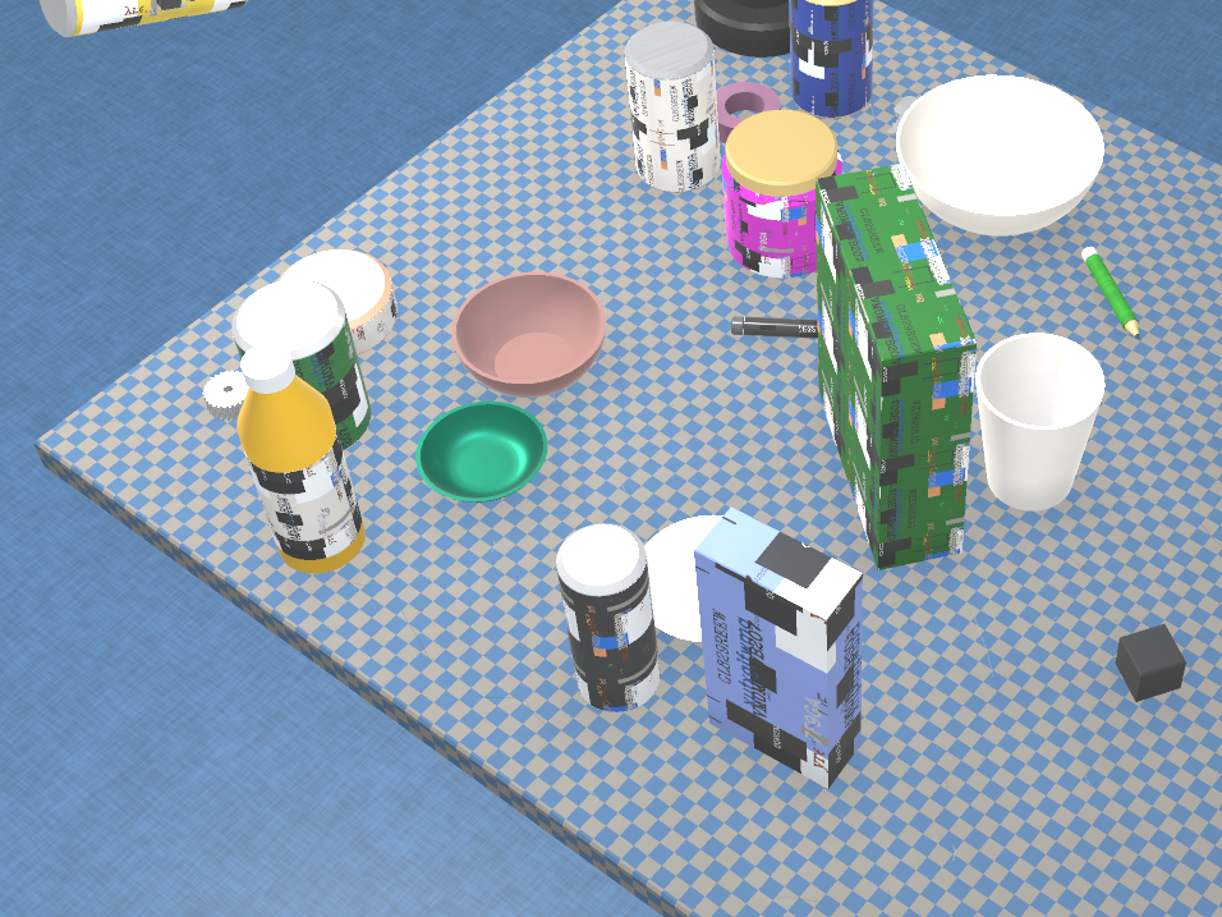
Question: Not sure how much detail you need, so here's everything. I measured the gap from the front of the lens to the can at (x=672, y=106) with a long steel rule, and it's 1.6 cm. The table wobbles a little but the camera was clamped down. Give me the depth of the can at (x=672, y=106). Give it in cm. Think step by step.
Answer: 1.6 cm can't be right, so I'll go by the picture.
Actual size ≈ 13.2 cm
Endpoints: (667, 21), (678, 192)
Size in the image = √((678 - 667)² + (192 - 21)²) = 171 px
Focal length ≈ 2090 px
Distance from the camera = focal length · actual size / size in the image = 2090 · 13.2 / 171 = 161.3 cm
